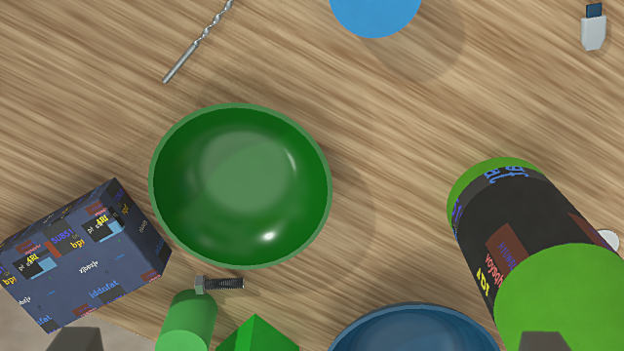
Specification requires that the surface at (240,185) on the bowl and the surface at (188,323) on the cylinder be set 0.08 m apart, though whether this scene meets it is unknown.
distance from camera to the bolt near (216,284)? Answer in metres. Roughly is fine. Approx. 0.38 m
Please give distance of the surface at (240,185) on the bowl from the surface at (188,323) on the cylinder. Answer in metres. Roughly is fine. Approx. 0.09 m
